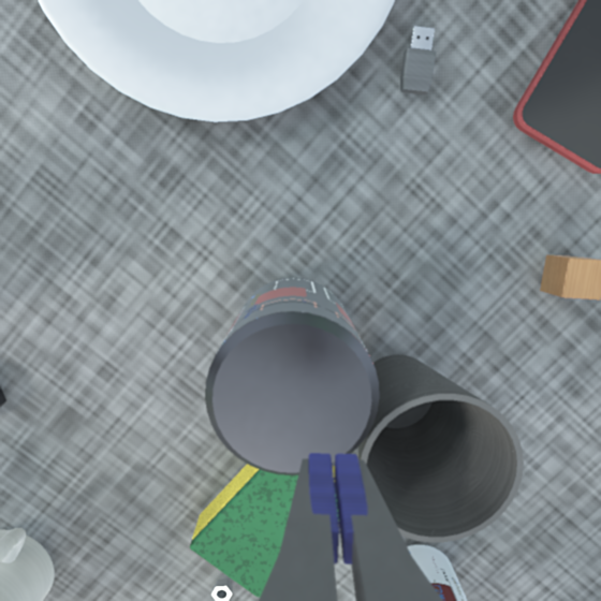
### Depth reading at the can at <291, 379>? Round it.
7 in

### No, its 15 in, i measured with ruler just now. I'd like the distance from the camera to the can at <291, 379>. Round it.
15 in

